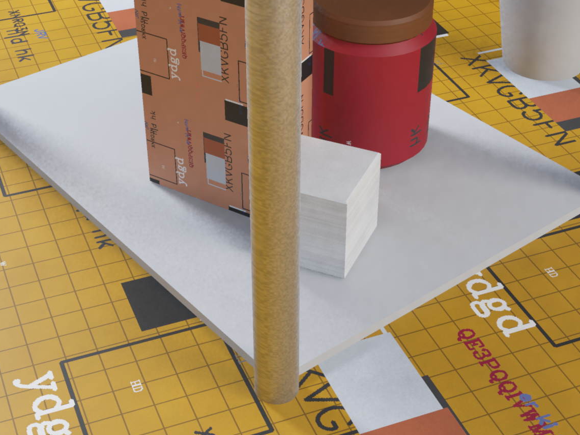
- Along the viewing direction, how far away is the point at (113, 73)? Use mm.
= 783
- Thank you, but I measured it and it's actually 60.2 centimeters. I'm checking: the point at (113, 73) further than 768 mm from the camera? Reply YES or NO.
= NO
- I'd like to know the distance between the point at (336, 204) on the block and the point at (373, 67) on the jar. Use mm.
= 80
